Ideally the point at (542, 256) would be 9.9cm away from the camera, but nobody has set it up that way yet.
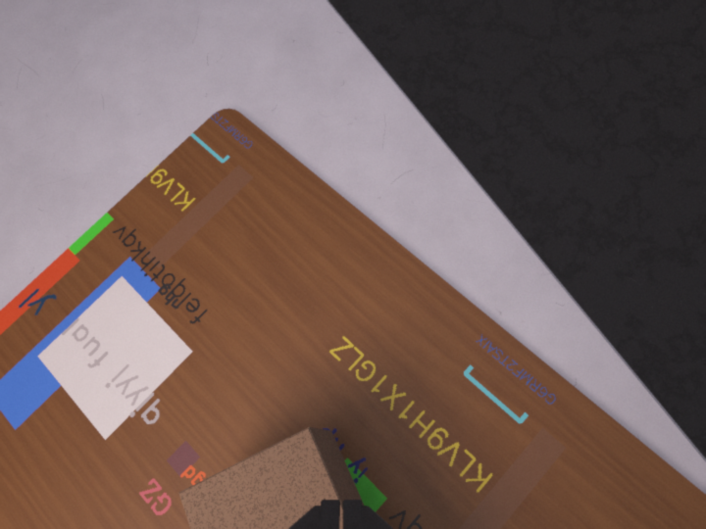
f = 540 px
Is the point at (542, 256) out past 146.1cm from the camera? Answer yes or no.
No

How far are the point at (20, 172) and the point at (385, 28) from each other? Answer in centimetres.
Around 99cm.

